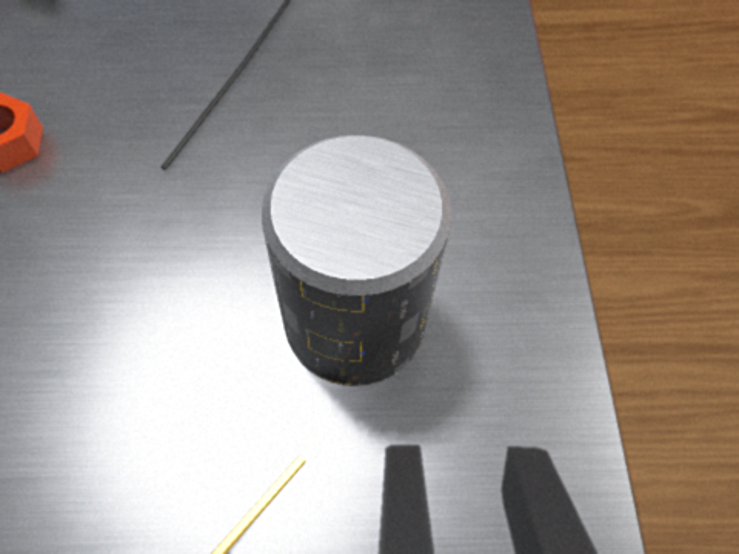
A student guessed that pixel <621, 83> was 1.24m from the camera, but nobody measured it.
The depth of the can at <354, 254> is 0.253m.
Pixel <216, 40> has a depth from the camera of 0.454m.
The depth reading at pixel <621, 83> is 1.551m.
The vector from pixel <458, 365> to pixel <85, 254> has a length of 0.212m.
